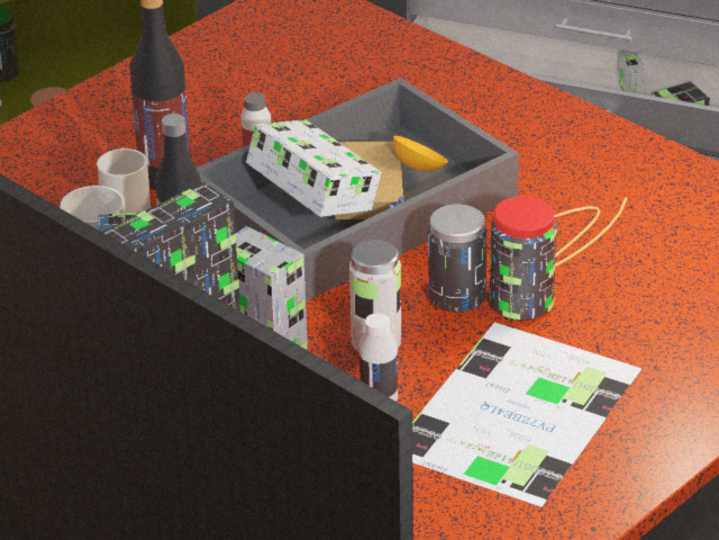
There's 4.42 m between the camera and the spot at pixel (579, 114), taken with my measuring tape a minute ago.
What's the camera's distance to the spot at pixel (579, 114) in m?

4.42 m.

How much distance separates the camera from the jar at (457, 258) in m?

3.88 m.

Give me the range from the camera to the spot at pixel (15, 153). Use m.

4.35 m.

